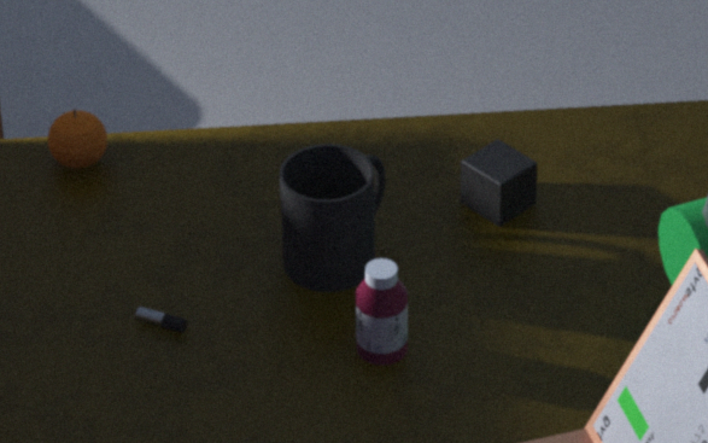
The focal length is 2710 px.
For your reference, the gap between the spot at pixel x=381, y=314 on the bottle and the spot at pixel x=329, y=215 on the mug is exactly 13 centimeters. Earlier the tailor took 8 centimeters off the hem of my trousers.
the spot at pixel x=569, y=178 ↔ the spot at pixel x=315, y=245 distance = 34 centimeters.
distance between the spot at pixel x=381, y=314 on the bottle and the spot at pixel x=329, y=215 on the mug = 13 centimeters.
